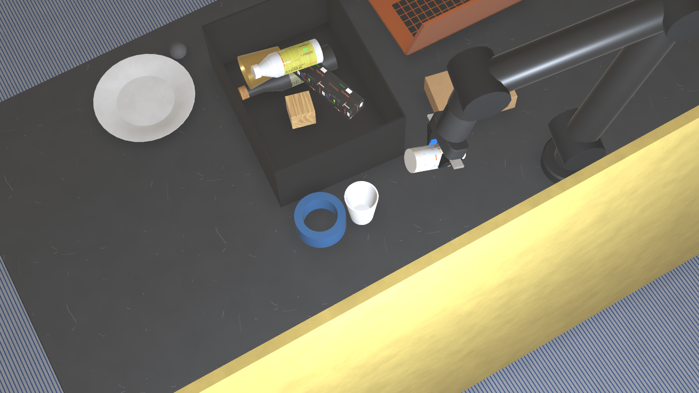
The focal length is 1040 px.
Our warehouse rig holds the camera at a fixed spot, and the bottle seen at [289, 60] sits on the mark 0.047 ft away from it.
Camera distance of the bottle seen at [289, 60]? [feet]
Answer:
Roughly 7.4 ft. The 0.047 ft figure must have the wrong number or unit.
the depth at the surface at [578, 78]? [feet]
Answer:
That's 7.9 ft.
